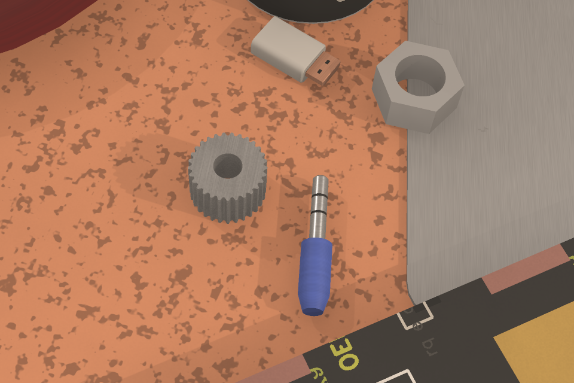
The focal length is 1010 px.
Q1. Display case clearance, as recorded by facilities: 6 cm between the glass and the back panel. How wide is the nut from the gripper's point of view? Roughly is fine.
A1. approximately 4 cm

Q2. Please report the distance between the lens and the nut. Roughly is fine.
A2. approximately 43 cm

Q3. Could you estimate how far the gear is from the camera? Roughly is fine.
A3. approximately 40 cm

